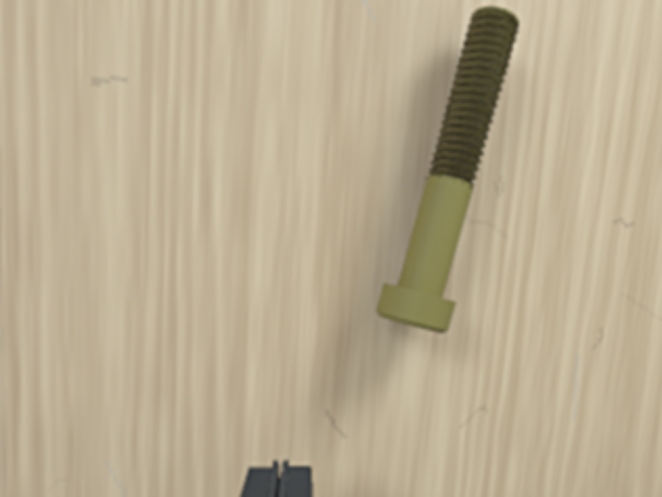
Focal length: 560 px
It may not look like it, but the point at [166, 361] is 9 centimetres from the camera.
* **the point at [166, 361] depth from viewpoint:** 9 centimetres
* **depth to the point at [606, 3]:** 11.4 centimetres
